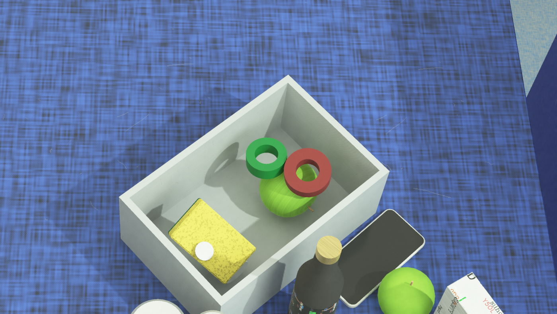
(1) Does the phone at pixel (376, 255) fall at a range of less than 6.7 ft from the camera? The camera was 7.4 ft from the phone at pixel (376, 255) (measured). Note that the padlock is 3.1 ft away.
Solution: No
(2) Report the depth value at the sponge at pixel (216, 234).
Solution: Roughly 7 ft
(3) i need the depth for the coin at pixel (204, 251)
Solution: Roughly 6.9 ft
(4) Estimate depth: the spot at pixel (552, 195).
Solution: Roughly 9.3 ft
